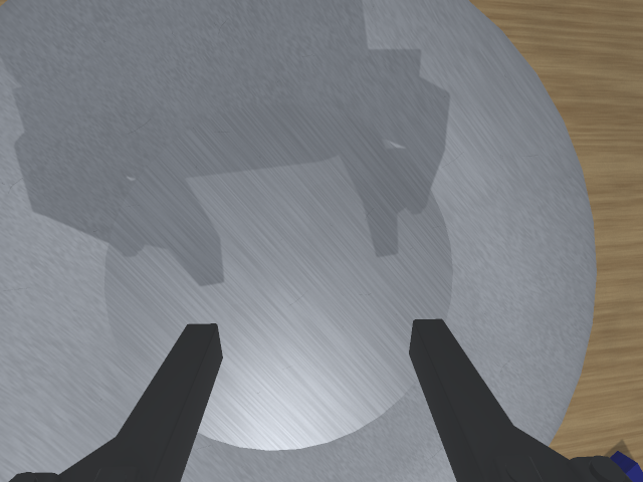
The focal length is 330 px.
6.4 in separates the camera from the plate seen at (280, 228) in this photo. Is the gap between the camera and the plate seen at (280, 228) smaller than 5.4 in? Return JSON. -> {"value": false}
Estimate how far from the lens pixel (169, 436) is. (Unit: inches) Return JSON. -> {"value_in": 3.2}
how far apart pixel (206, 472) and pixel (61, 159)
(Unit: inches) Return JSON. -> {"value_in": 6.1}
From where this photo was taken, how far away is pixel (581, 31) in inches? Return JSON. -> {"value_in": 7.7}
